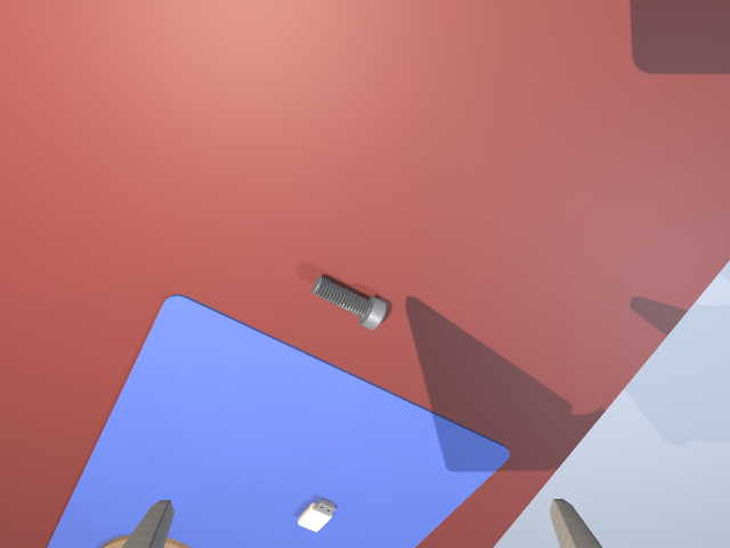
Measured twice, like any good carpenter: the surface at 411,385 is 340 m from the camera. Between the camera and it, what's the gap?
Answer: It looks closer to 344 mm, so I'd double-check that 340 m.
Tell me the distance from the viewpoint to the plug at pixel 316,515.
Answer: 396 mm.
